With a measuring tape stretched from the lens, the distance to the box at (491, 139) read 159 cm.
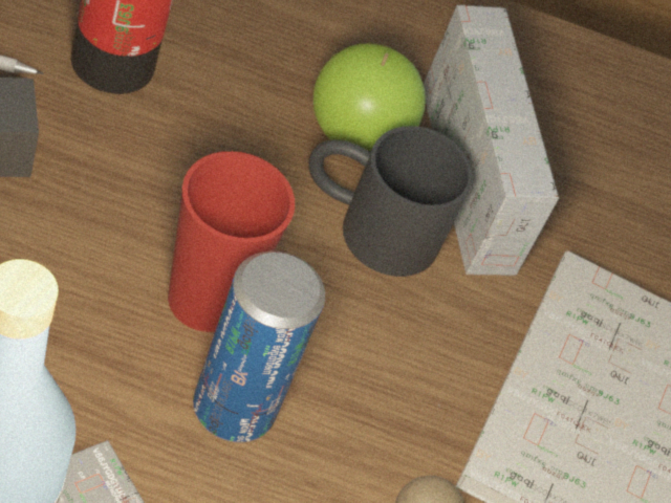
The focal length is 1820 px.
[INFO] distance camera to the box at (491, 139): 159 cm
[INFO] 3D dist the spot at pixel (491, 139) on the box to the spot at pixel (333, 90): 15 cm
